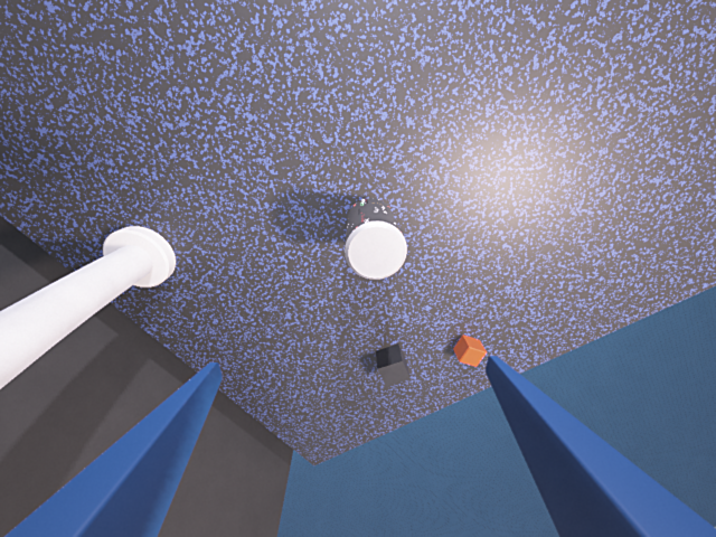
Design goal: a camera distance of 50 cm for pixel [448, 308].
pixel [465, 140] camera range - 37 cm
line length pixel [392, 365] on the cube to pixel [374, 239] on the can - 26.1 cm
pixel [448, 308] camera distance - 47.9 cm
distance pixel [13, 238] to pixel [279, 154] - 48.9 cm
